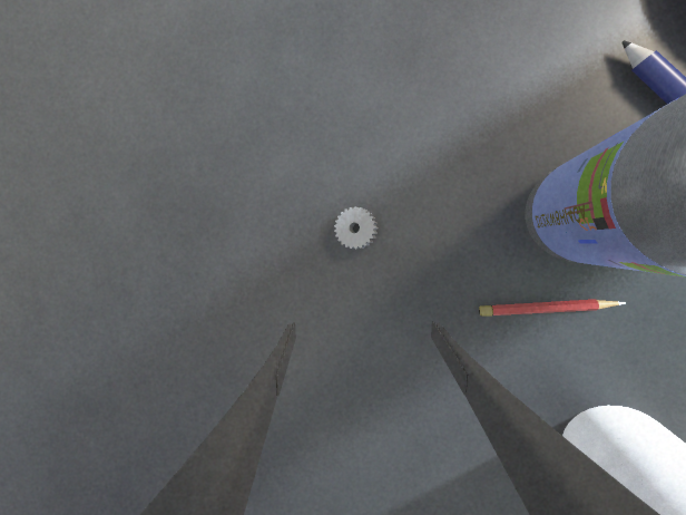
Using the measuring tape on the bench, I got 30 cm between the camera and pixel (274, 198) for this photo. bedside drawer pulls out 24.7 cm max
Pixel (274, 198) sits 30 cm from the camera.
